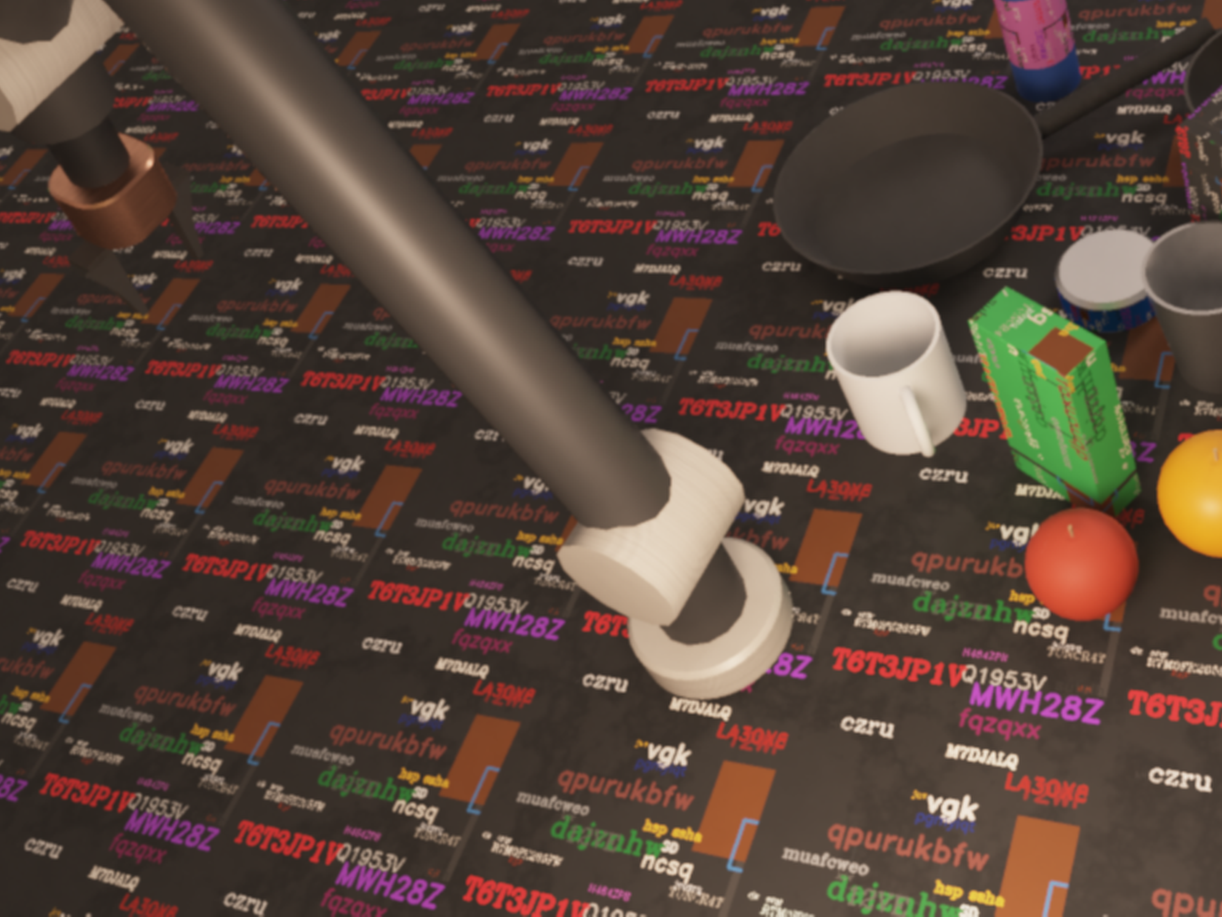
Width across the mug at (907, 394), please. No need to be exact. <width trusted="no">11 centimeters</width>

approx. 8 centimeters

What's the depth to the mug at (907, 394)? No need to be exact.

approx. 108 centimeters

